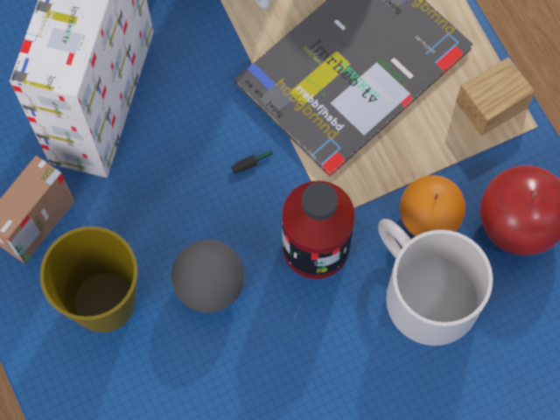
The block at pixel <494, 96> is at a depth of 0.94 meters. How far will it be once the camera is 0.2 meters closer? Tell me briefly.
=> It works out to 0.74 meters.
